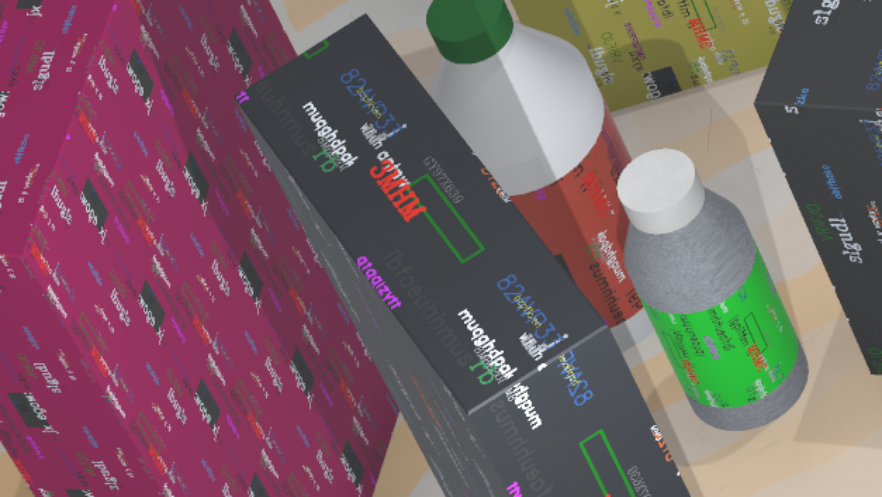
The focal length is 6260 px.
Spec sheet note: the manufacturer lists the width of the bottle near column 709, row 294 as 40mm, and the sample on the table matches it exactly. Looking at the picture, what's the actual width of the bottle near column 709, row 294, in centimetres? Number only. 4
